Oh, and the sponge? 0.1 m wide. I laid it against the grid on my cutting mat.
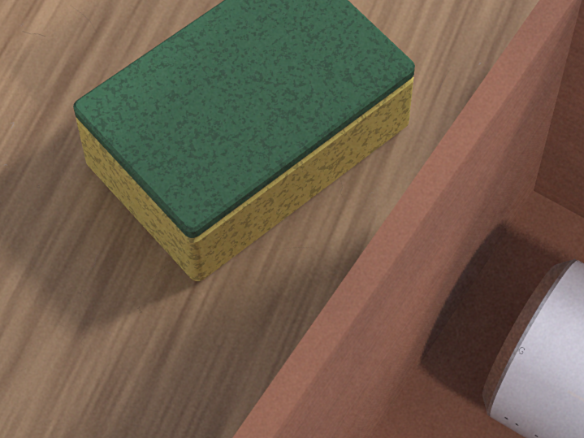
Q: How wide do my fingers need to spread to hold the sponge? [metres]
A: 0.1 m
